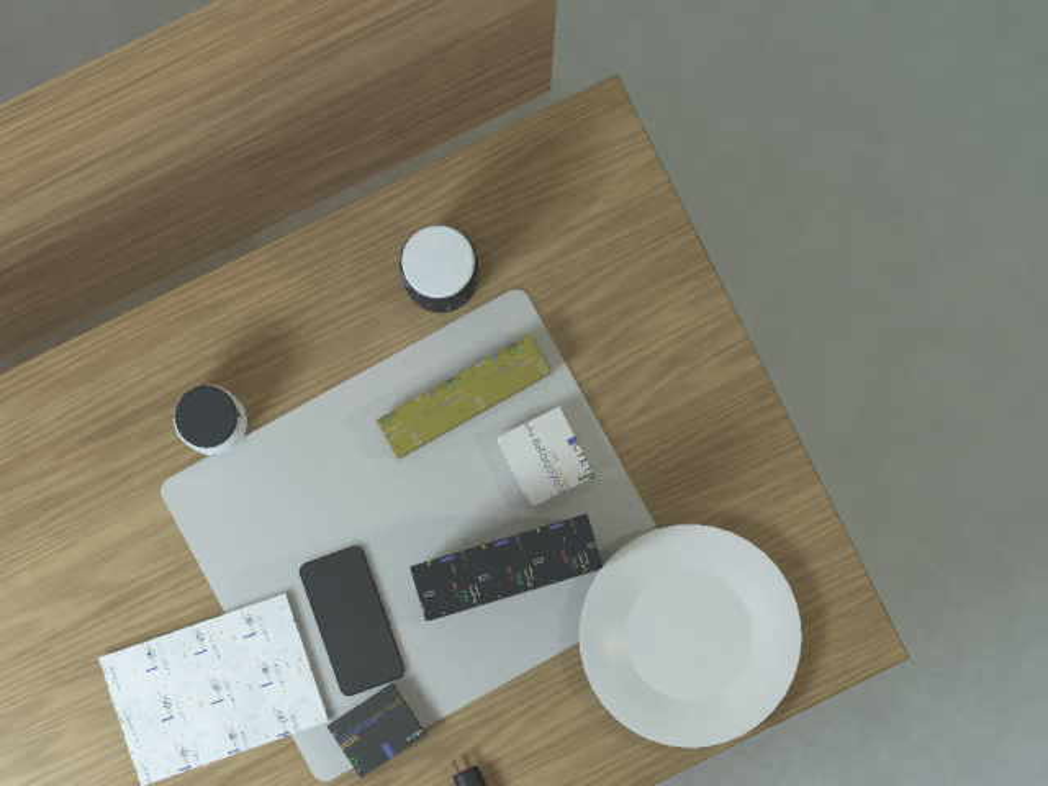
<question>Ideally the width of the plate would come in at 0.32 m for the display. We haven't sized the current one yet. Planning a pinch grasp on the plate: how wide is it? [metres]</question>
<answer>0.24 m</answer>
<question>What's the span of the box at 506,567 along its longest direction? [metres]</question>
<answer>0.2 m</answer>
